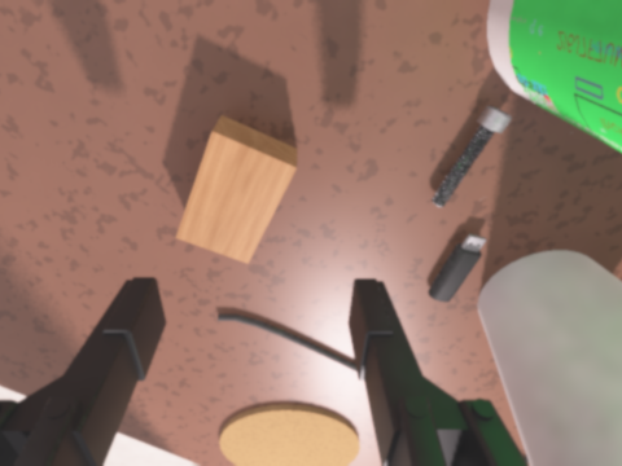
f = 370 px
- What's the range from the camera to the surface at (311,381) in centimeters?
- 22.7cm
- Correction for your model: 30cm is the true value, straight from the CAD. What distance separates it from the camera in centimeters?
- 30cm
